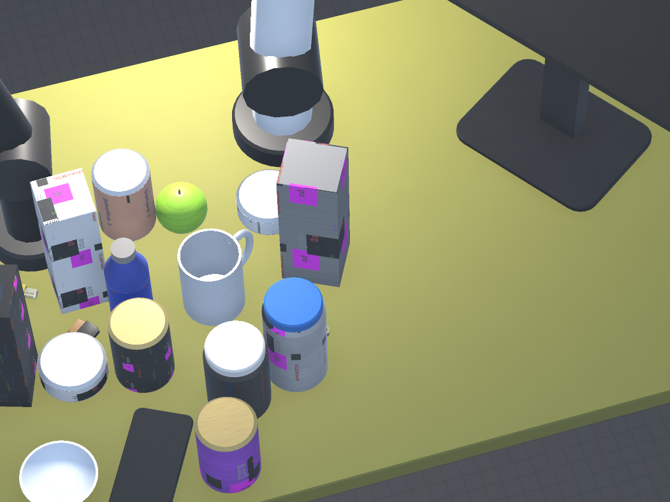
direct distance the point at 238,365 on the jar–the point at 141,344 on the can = 0.12 m
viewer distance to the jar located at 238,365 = 2.79 m
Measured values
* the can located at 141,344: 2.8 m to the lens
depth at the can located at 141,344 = 2.8 m
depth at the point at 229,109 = 3.13 m
